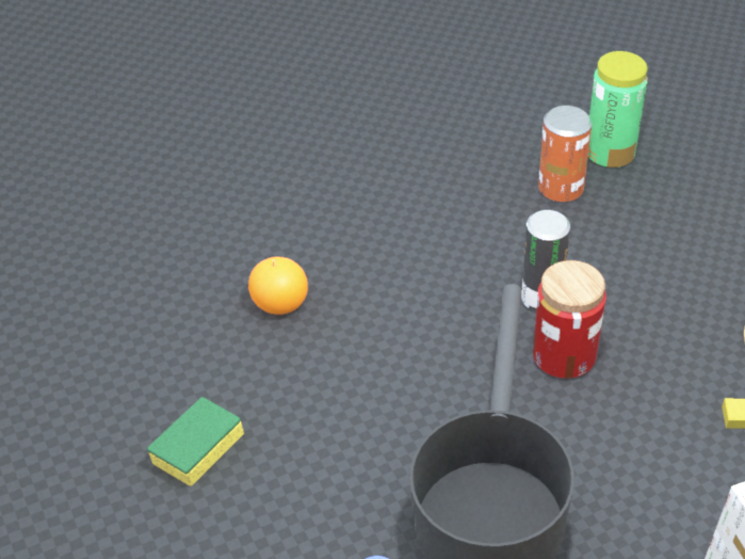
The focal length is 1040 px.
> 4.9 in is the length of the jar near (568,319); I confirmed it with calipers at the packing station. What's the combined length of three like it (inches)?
14.7 in
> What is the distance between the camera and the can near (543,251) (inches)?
43.5 in
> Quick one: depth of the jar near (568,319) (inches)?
41.1 in
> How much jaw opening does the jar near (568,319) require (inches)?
2.6 in
